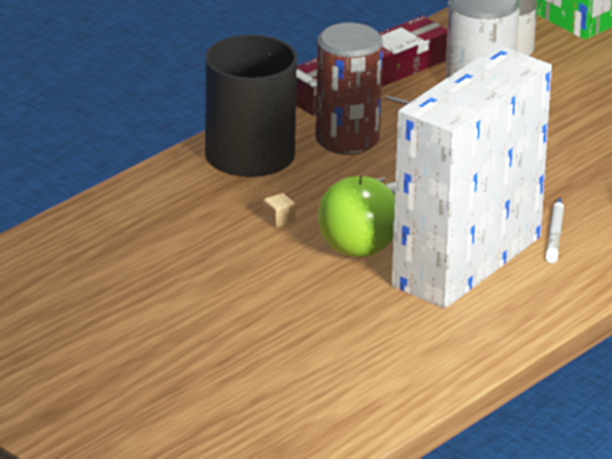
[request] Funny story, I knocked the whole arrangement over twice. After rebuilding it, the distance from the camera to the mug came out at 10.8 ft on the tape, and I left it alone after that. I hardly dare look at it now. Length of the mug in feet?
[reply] About 0.5 ft.
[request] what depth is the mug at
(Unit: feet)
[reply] 10.8 ft.
